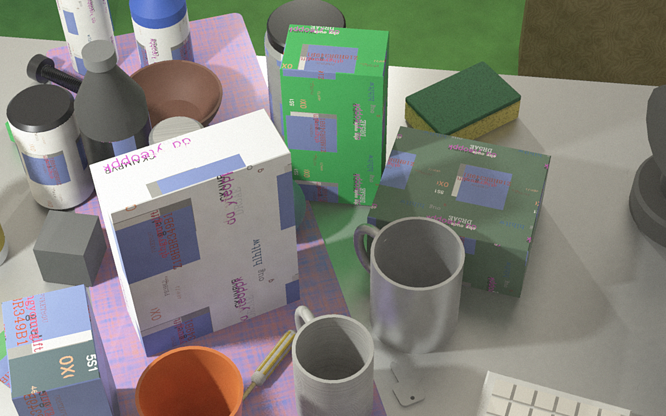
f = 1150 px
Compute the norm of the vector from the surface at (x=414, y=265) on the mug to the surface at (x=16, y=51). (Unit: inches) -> 22.4 inches
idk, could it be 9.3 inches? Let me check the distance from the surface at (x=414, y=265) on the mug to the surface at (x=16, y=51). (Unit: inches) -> 22.4 inches
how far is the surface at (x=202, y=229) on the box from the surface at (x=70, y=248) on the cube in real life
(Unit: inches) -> 7.2 inches
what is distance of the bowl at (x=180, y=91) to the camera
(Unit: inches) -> 50.2 inches
